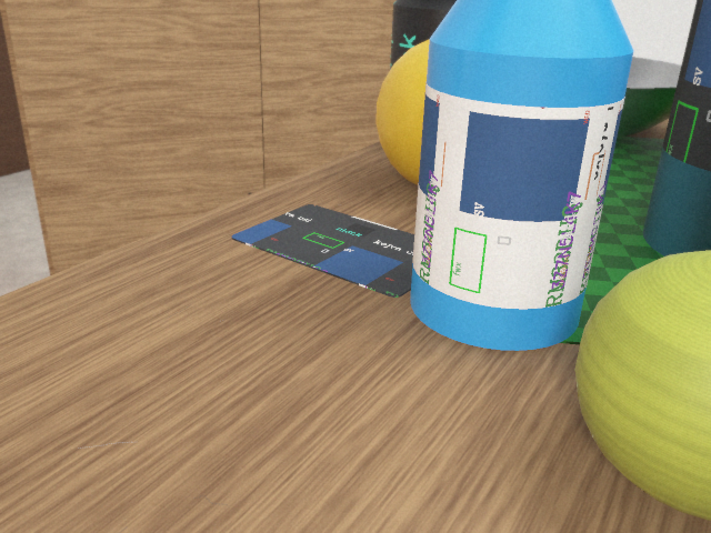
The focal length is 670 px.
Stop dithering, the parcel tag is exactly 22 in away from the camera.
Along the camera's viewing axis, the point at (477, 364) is 8 in out.
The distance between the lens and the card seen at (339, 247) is 10.9 in.
